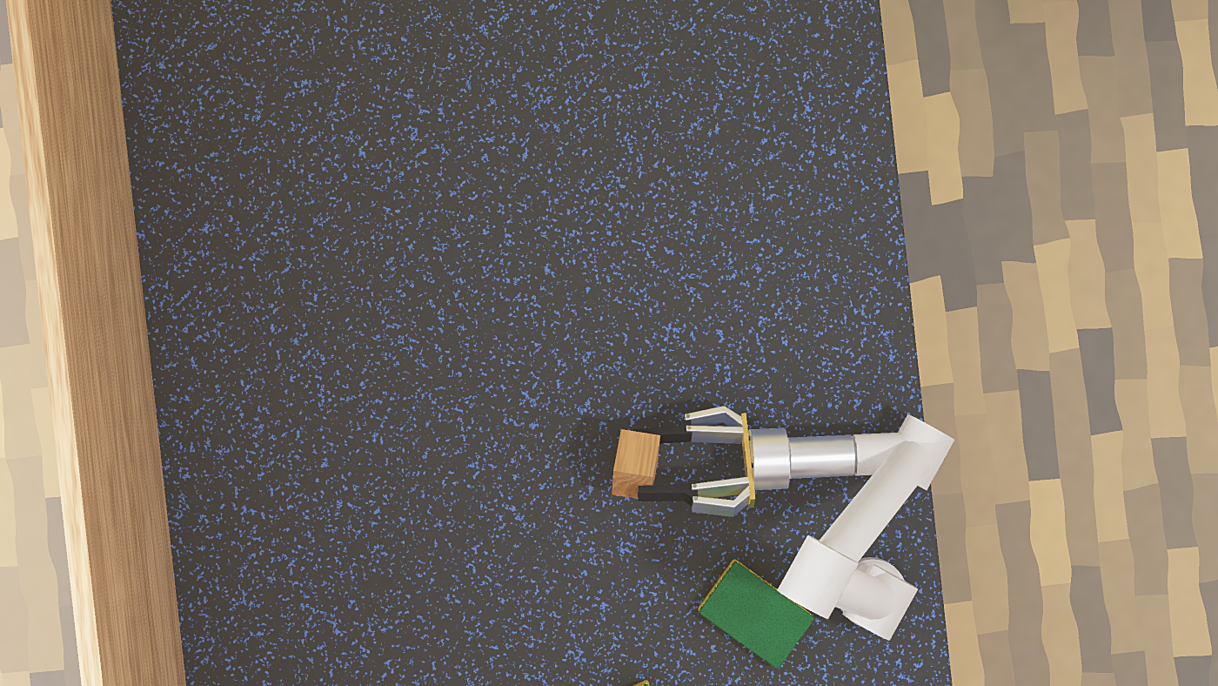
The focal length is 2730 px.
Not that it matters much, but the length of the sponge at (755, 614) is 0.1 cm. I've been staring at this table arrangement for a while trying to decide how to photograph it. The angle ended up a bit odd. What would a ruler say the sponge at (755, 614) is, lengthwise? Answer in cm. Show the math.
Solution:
0.1 cm can't be right, so I'll go by the picture.
Distance from the camera: about 304.7 cm
Opposite edges: (715, 585), (796, 642)
Apparent size = sqrt((796 - 715)^2 + (642 - 585)^2) = 99 px
True size = distance from the camera * apparent size / focal length = 304.7 * 99 / 2730 = 11.0 cm
